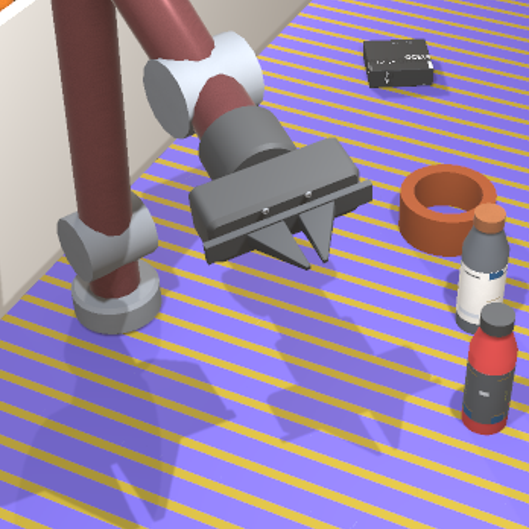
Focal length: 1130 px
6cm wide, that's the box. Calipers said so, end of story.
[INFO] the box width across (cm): 6
